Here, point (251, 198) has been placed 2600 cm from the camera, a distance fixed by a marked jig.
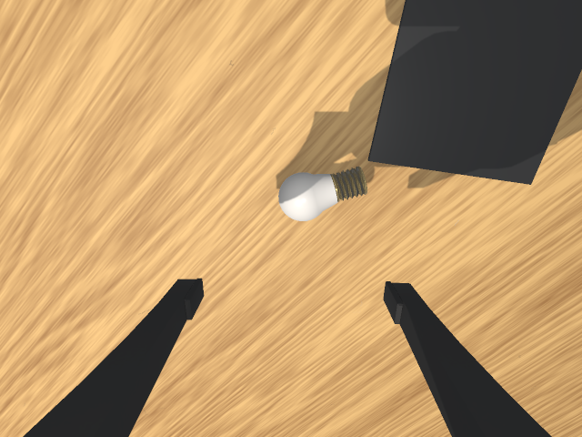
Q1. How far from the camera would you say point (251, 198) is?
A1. About 18.1 cm, going by the photo. Is 2600 cm a typo?

